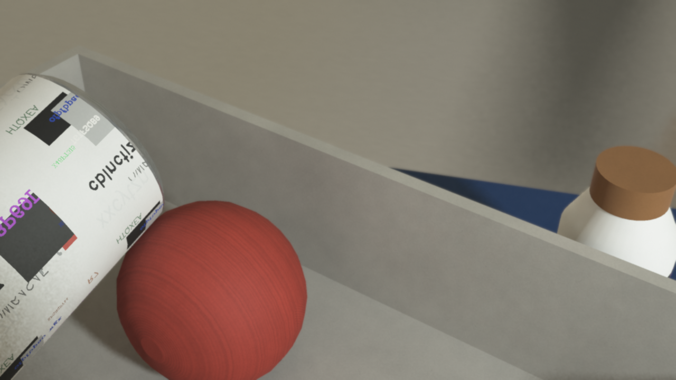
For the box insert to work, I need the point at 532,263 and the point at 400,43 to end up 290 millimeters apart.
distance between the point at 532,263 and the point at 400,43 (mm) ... 1666
